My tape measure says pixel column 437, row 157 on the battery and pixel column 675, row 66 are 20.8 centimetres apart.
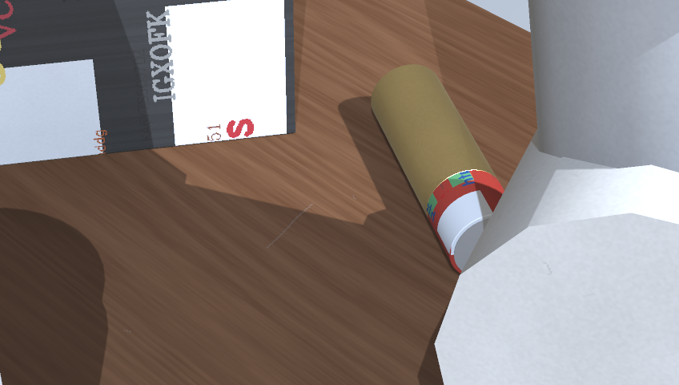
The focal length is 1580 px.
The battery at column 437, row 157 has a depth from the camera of 41.5 centimetres.
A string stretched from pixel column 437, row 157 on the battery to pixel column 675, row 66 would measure 20.8 centimetres.
